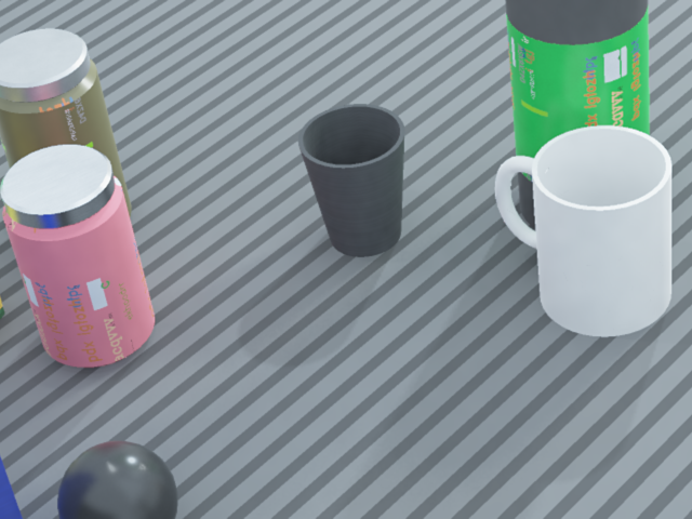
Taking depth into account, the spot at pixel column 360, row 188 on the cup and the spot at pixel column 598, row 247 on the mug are 16.9cm apart.
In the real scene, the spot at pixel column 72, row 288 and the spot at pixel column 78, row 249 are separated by 3cm, point to point.
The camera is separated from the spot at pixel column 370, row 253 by 116.9cm.
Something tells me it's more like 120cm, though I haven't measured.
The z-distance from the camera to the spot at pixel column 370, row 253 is 116.9cm.
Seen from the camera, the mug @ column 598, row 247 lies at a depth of 103.9cm.
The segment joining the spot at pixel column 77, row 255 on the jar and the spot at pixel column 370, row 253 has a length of 21.1cm.
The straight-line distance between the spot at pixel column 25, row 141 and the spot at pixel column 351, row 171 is 21.6cm.
